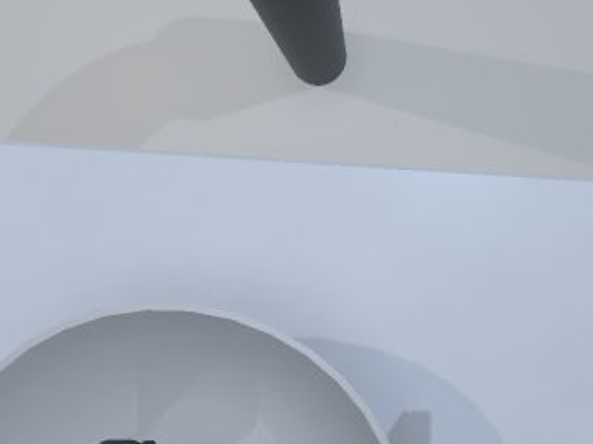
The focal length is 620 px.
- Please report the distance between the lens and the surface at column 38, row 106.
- Its depth is about 104.3 centimeters.
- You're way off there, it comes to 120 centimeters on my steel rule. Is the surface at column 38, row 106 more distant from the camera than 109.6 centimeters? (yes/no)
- Yes.
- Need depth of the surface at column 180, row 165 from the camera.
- 33.9 centimeters.
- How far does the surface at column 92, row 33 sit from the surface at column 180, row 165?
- I get 94.1 centimeters.
